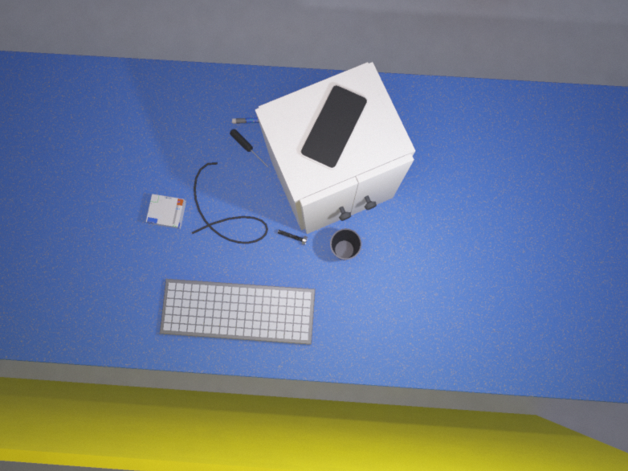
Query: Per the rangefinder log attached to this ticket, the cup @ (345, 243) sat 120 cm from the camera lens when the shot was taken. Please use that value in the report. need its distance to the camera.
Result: 120 cm
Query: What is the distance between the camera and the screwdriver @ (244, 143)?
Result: 123 cm
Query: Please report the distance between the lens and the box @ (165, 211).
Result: 119.8 cm
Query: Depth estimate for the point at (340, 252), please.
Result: 119.7 cm
